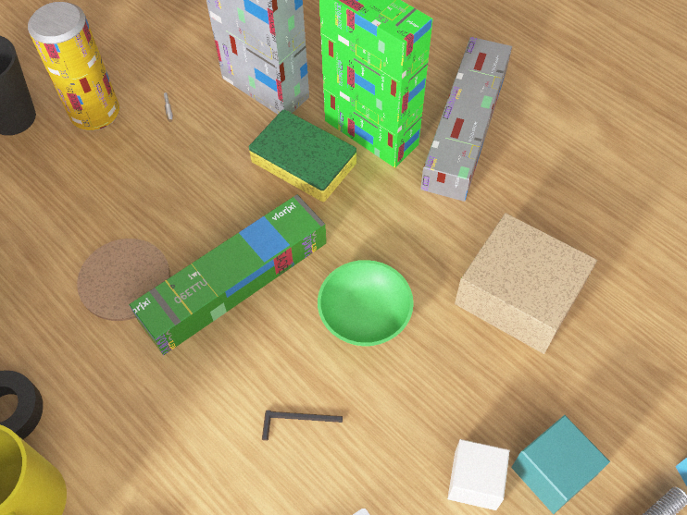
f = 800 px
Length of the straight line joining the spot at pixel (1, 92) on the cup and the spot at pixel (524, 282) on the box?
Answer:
52.9 cm.
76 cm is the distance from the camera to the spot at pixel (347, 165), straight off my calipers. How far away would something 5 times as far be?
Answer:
380 cm.
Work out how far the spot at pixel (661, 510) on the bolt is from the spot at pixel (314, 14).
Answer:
60.3 cm.
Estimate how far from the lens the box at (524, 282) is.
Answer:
66 cm.
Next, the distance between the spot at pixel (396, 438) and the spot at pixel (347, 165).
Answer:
26.3 cm.
